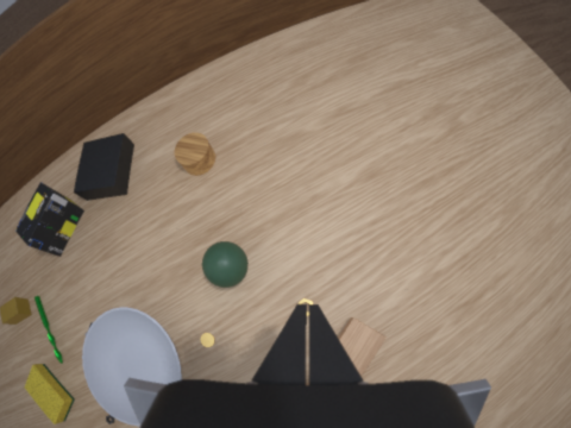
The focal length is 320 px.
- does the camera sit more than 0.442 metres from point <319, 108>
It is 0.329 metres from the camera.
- no
